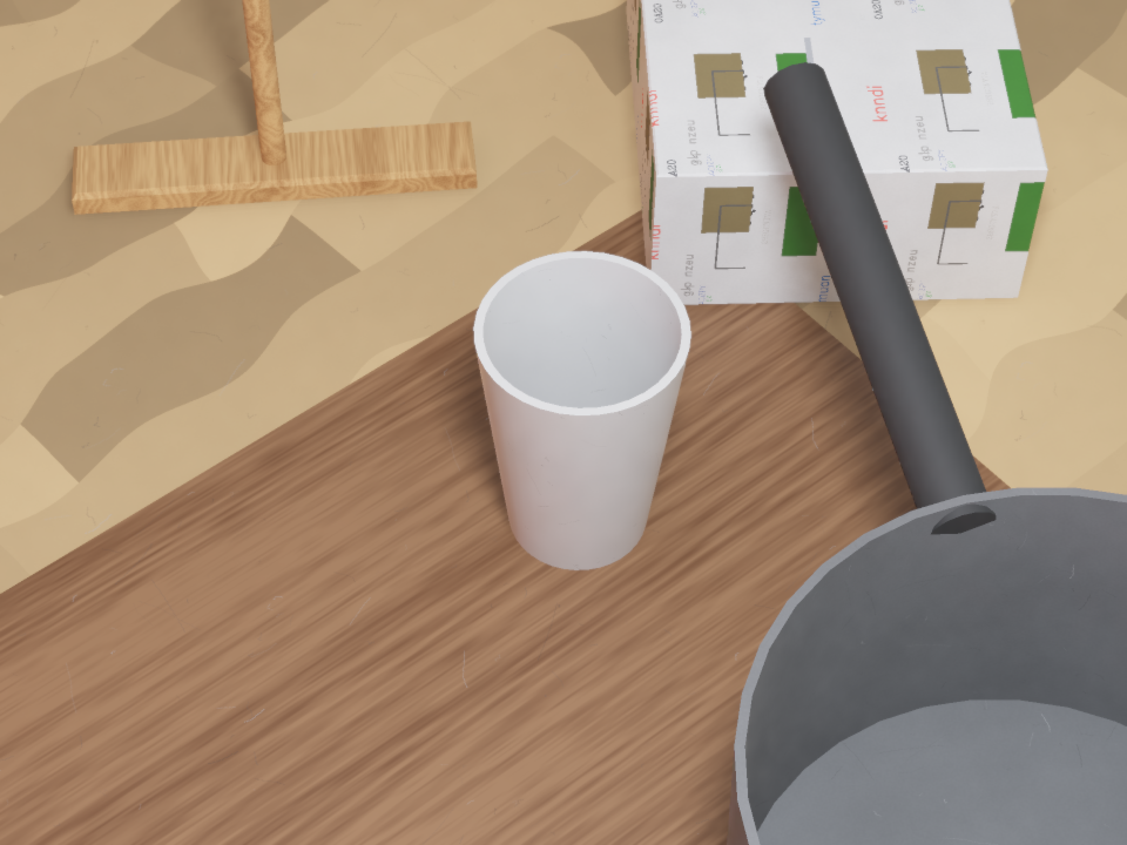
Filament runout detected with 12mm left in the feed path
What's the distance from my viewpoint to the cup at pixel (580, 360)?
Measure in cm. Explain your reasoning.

True size: about 6.4 cm
Edges: (484, 386), (668, 431)
Size in the image = sqrt((668 - 484)^2 + (431 - 386)^2) = 189 px
Focal length: about 2420 px
Depth = focal length * true size / size in the image = 2420 * 6.4 / 189 = 81.9 cm
